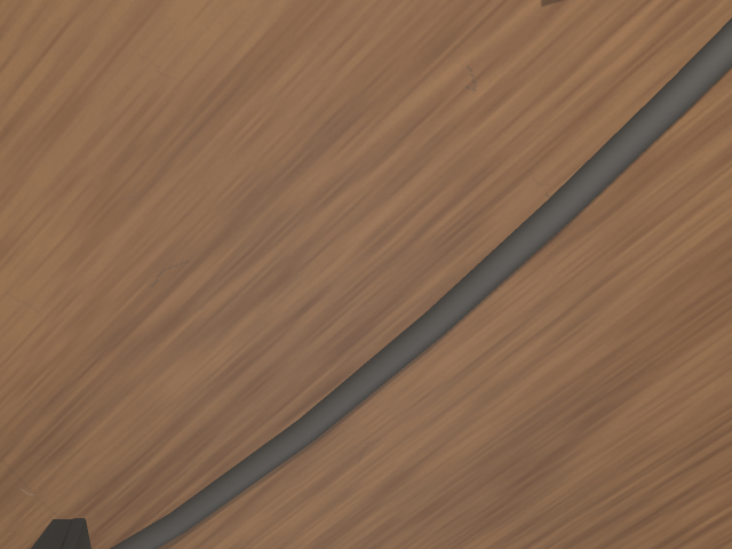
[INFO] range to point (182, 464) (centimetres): 25
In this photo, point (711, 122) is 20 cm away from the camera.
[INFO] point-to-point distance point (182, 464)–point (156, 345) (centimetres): 4
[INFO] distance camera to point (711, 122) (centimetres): 20
